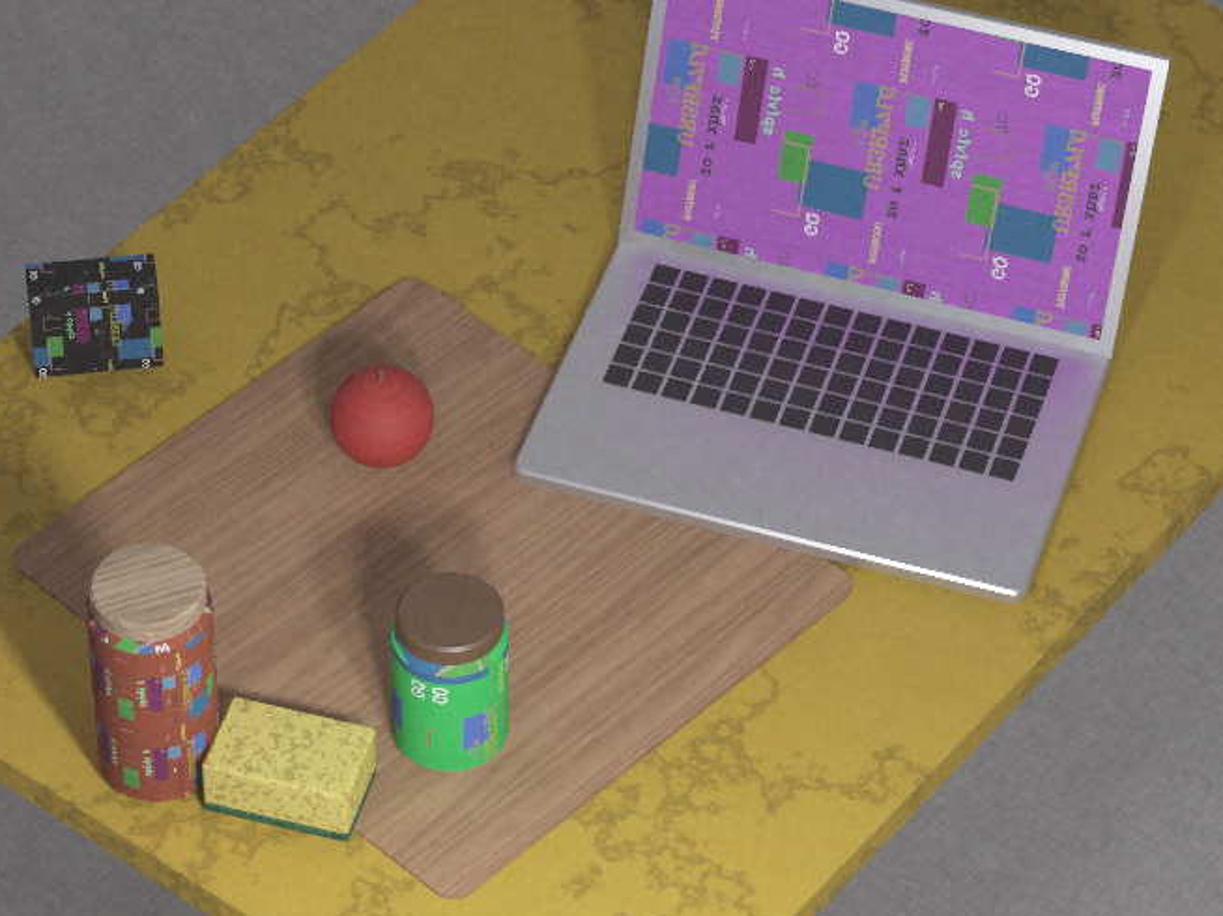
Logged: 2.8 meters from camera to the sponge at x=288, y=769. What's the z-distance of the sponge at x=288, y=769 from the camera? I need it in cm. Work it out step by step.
Depth = 280.0 cm (from the question)
So the depth is 280.0 cm.
